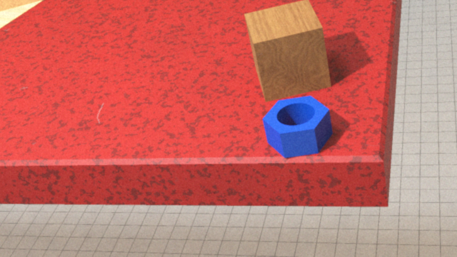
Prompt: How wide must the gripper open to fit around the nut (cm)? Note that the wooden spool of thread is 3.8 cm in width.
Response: 2.9 cm.

